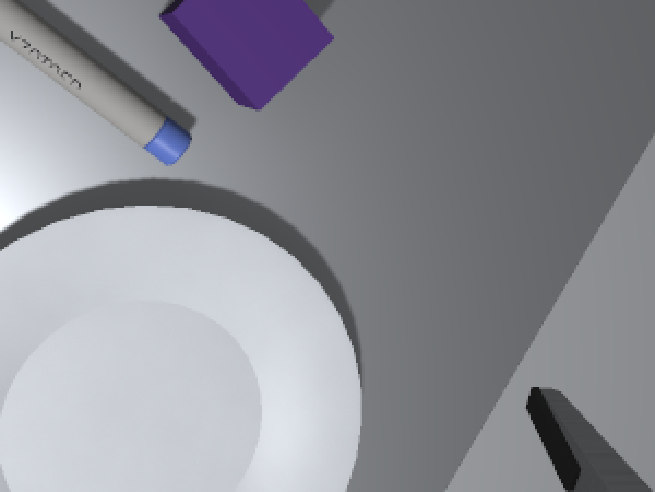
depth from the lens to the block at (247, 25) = 26.1 cm
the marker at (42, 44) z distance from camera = 25.2 cm
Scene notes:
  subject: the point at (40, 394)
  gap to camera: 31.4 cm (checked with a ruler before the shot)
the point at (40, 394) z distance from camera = 31.4 cm
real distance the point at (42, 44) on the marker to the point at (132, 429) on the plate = 16.7 cm
